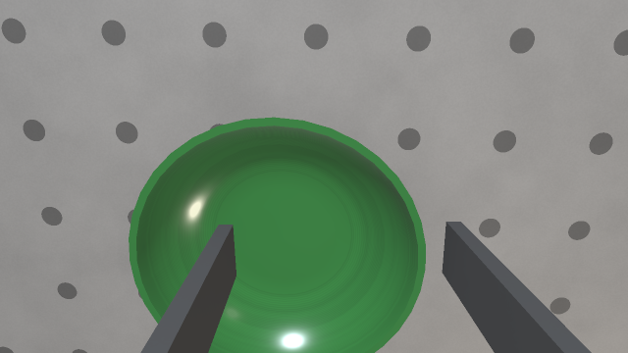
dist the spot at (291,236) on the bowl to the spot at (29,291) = 5.5 inches
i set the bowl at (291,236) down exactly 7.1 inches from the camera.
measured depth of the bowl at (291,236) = 7.1 inches
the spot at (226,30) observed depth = 6.2 inches
